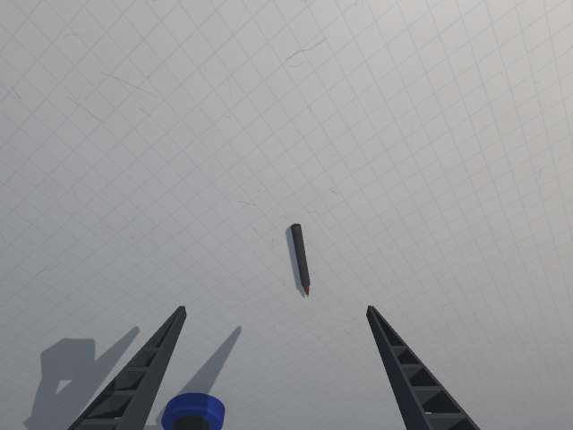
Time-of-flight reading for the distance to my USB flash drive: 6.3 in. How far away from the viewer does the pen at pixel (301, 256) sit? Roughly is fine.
10 in.

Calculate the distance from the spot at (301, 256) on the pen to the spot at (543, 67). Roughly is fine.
11 in.

